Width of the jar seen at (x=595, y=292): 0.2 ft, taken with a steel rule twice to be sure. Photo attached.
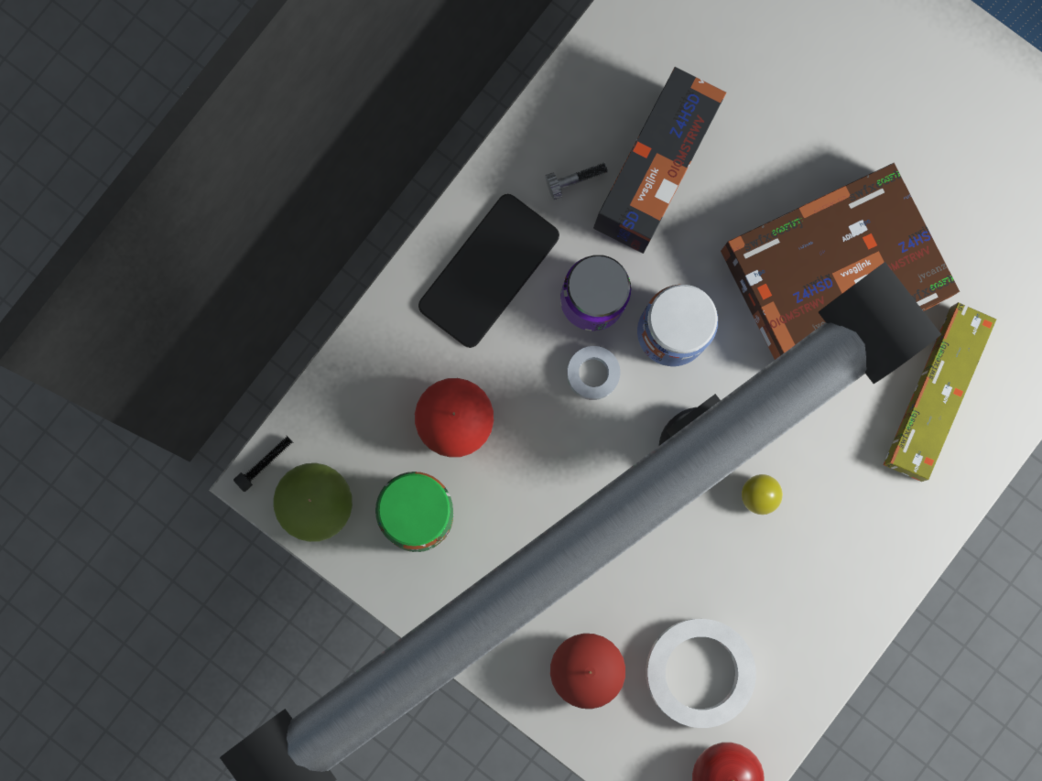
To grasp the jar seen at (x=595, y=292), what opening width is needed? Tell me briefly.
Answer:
0.2 ft
